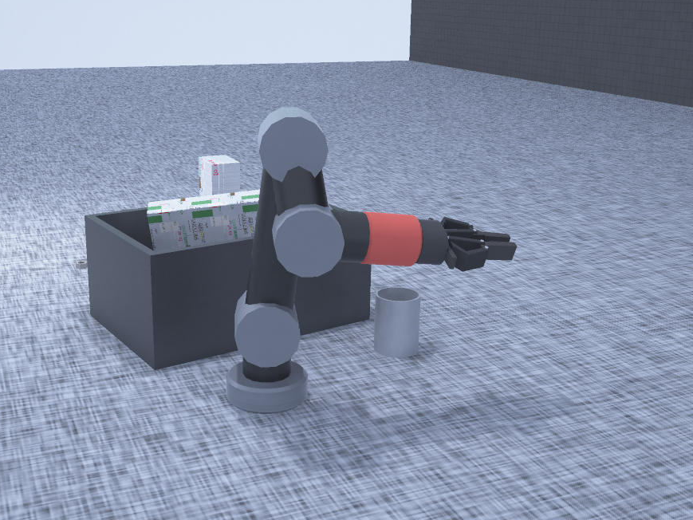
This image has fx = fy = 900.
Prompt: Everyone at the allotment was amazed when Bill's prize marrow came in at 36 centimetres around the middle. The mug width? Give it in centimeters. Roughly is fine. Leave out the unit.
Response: 6

